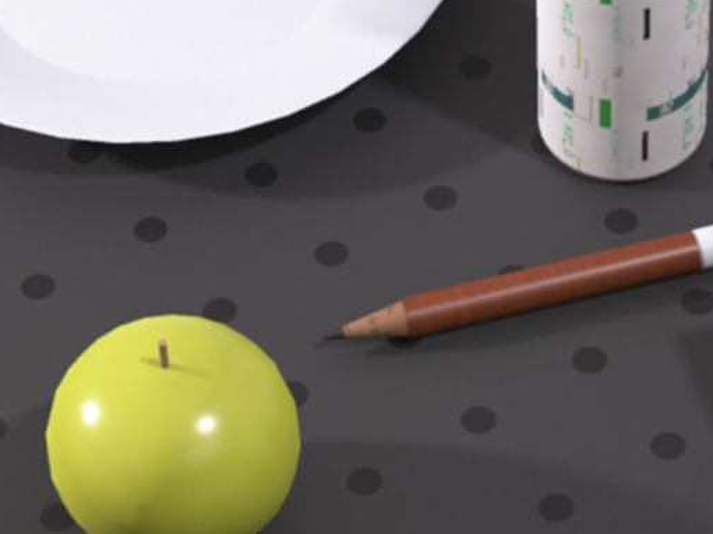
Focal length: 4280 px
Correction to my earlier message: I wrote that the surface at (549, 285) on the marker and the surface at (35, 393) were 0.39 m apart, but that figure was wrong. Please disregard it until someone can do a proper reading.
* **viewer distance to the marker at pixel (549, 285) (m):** 1.31
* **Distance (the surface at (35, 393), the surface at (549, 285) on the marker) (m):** 0.16
